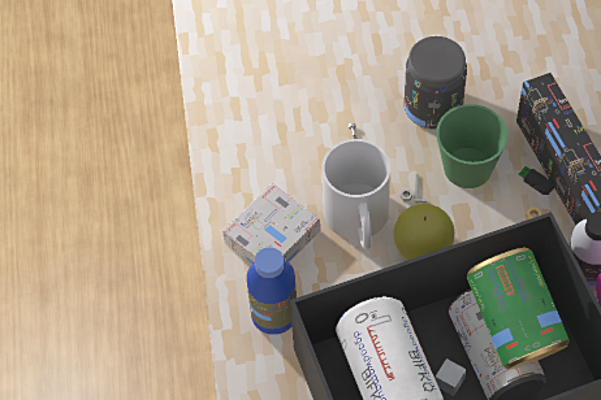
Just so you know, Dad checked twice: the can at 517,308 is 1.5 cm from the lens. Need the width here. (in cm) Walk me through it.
1.5 cm can't be right, so I'll go by the picture.
Depth ≈ 152.5 cm
Edge pixels: (485, 320), (549, 294)
Span in pixels = √((549 − 485)² + (320 − 294)²) = 69 px
Focal length ≈ 1480 px
True span = depth × span in pixels ÷ focal length = 152.5 × 69 ÷ 1480 = 7.1 cm
